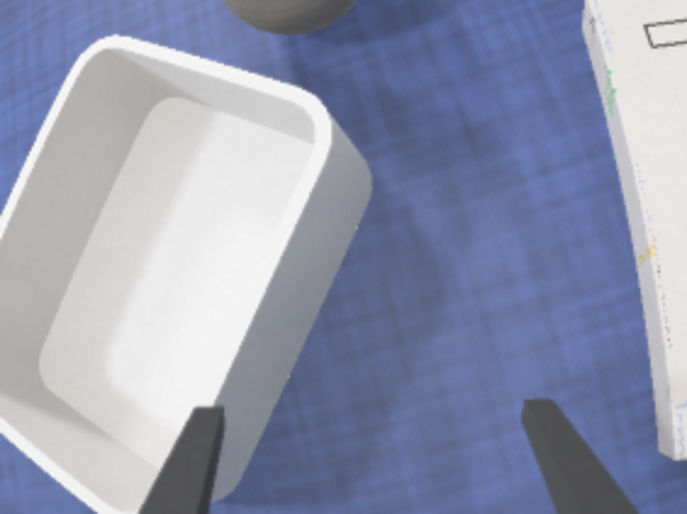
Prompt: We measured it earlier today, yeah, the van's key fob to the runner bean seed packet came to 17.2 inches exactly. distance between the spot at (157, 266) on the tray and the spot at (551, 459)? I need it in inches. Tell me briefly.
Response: Looks like 6.2 inches.

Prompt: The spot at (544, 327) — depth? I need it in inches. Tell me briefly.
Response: Close to 7.3 inches.

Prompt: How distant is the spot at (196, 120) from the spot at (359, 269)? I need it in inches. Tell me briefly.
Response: Looks like 3.3 inches.

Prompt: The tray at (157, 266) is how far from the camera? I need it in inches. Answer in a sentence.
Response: The camera is 8.7 inches from the tray at (157, 266).

